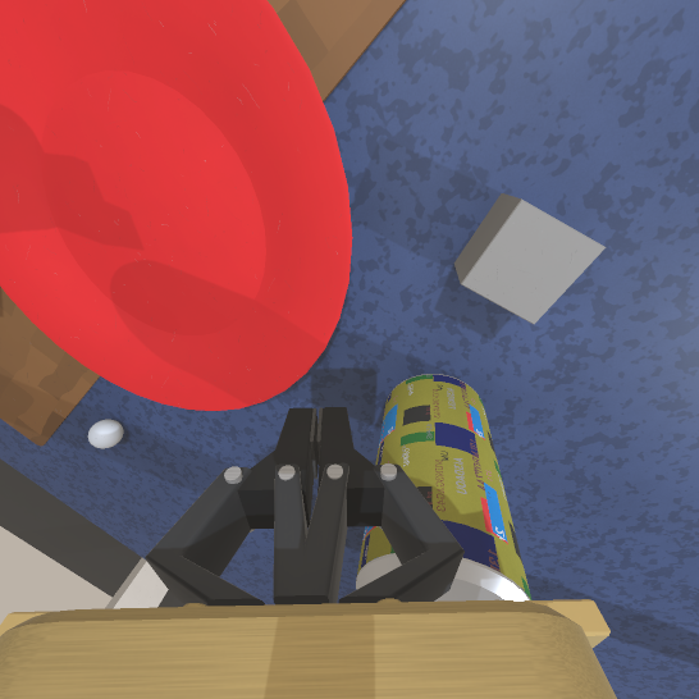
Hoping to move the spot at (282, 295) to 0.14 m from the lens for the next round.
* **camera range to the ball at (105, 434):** 0.286 m
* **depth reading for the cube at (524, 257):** 0.132 m
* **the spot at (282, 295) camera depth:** 0.192 m
